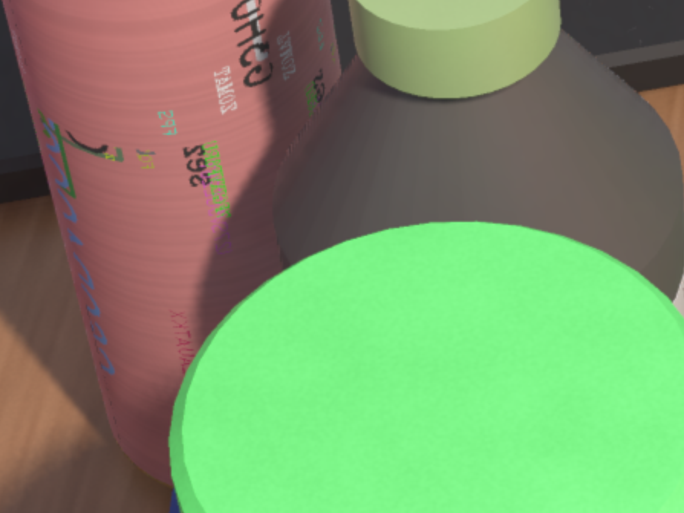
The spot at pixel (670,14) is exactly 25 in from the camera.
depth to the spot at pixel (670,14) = 25 in
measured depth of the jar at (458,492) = 15 in
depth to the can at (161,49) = 19 in
